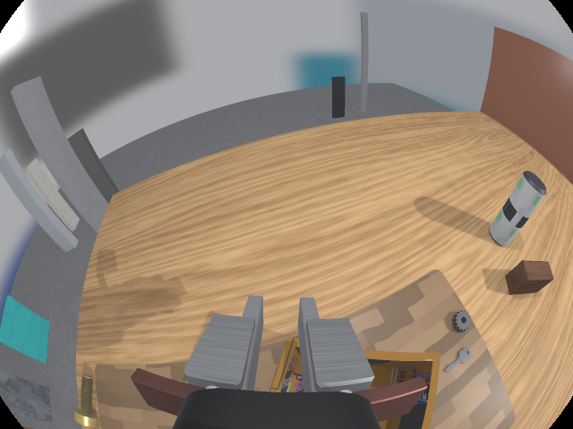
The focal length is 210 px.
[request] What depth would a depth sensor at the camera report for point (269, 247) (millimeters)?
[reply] 300 millimetres
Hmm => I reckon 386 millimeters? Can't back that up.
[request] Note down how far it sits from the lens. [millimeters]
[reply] 300 millimetres
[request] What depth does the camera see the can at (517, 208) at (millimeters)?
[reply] 183 millimetres
